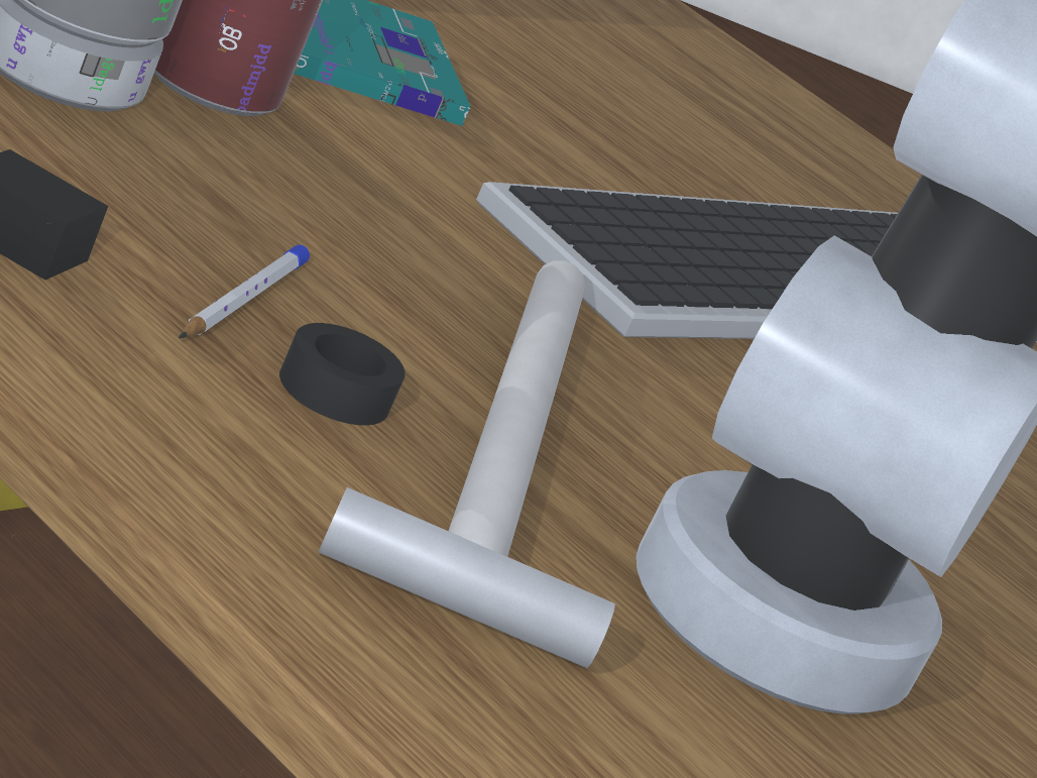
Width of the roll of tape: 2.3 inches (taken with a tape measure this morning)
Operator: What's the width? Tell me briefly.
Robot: 2.3 inches wide.
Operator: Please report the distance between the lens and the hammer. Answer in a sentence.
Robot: The camera is 46.6 inches from the hammer.
